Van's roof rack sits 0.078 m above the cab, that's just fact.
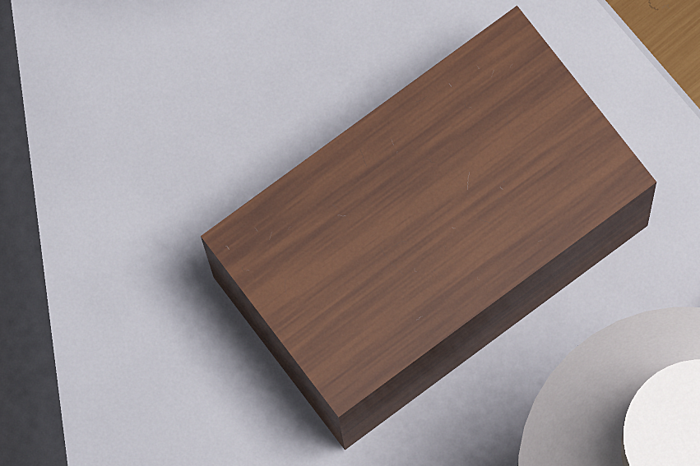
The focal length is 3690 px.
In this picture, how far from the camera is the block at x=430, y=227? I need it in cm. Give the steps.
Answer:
Physical span ~ 9.3 cm
Edges: (266, 347), (594, 104)
Span in pixels = sqrt((594 - 266)**2 + (347 - 104)**2) = 408 px
Distance from the camera = focal length * physical span / span in pixels = 3690 * 9.3 / 408 = 84.1 cm
